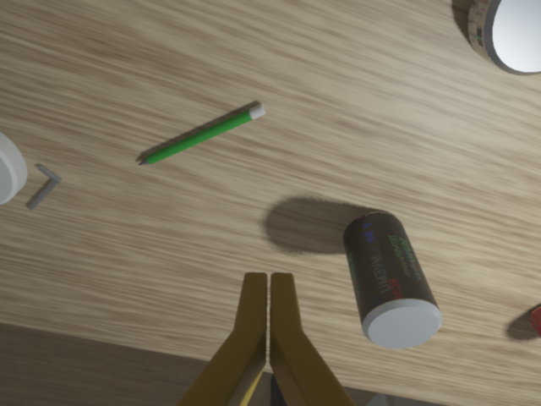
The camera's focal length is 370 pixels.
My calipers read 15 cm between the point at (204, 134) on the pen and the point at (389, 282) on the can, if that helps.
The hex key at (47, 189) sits 27 cm from the camera.
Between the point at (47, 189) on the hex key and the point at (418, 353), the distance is 39 cm.
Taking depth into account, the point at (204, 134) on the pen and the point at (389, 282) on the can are 15 cm apart.
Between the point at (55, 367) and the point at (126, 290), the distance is 154 cm.
